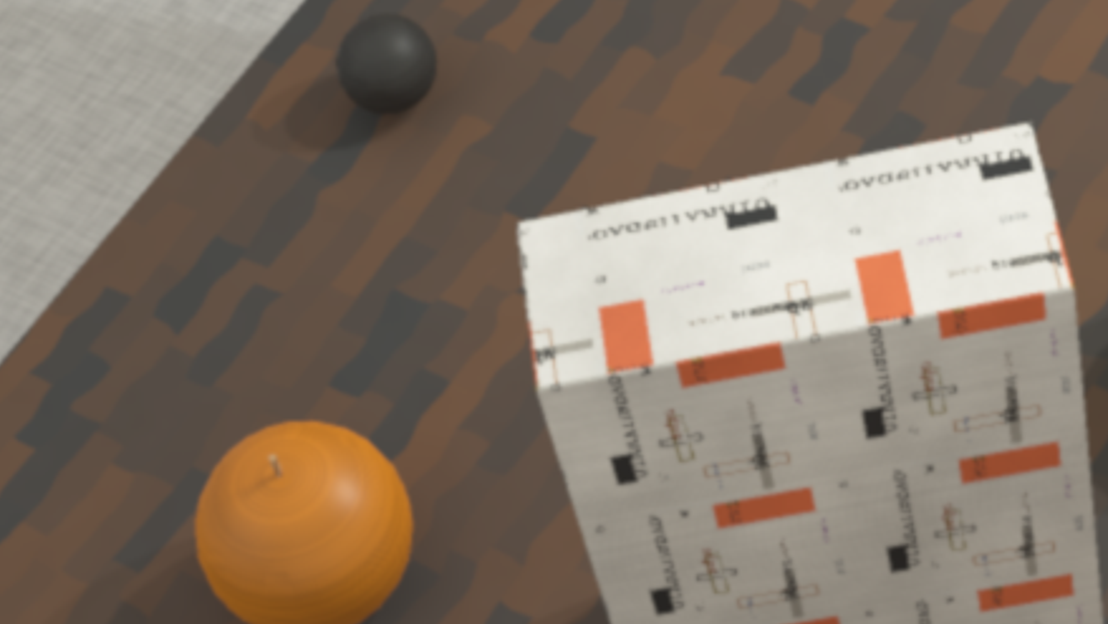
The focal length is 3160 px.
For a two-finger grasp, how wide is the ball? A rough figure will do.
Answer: Close to 4 cm.
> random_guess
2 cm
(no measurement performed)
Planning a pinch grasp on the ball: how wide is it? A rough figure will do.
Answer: 4 cm wide.
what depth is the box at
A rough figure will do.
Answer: About 93 cm from the camera.
